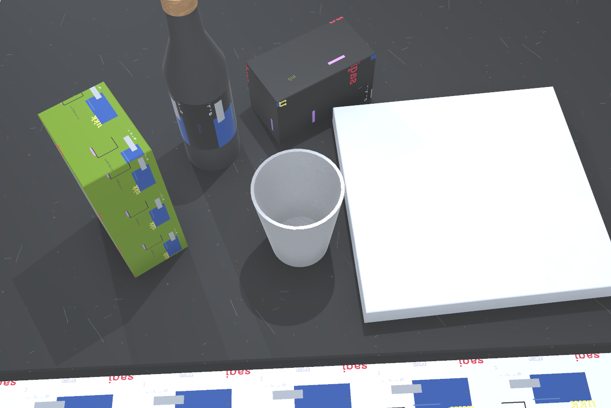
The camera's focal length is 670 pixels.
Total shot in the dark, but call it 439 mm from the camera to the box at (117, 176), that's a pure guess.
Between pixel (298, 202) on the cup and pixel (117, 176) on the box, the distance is 205 mm.
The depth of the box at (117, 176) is 536 mm.
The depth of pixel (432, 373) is 1452 mm.
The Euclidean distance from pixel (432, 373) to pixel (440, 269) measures 876 mm.
